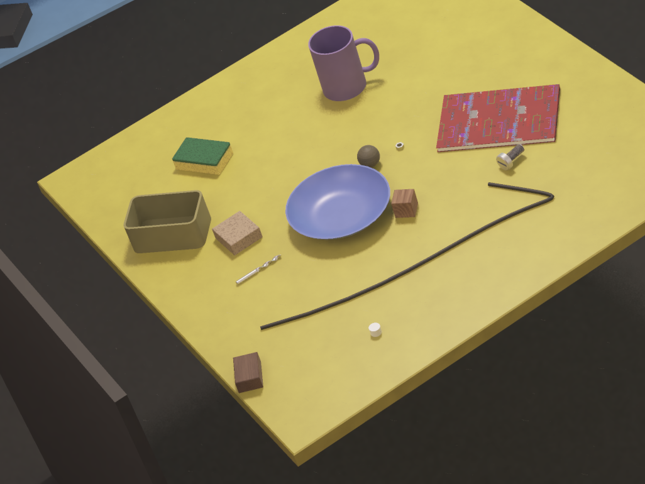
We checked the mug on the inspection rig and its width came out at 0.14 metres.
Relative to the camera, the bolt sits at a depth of 4.13 metres.
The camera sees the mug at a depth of 4.37 metres.
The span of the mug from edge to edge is 0.14 metres.
